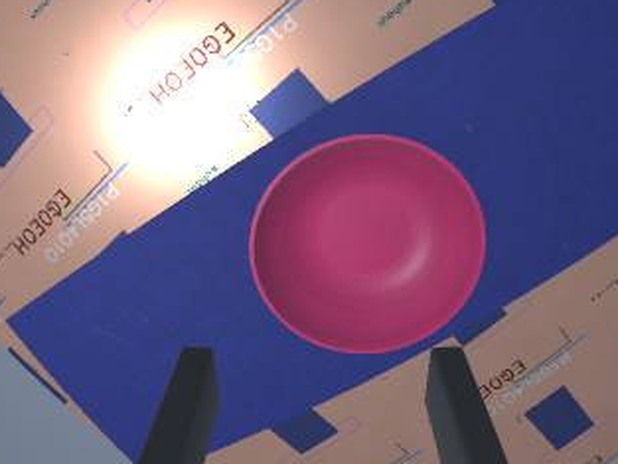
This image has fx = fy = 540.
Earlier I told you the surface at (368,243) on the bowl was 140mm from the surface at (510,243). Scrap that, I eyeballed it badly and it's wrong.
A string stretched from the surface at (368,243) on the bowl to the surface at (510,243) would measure 108mm.
